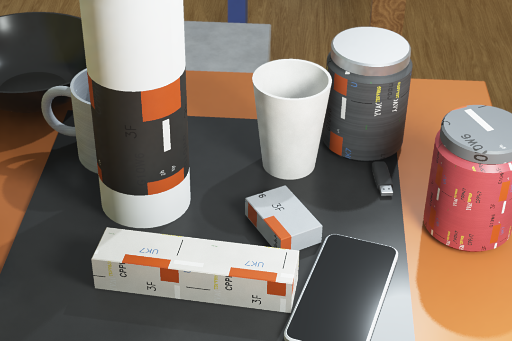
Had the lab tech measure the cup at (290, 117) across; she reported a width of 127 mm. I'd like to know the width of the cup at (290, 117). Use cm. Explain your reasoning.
Physical size = 12.7 cm, as given
There's nothing to calculate: the width is 12.7 cm.
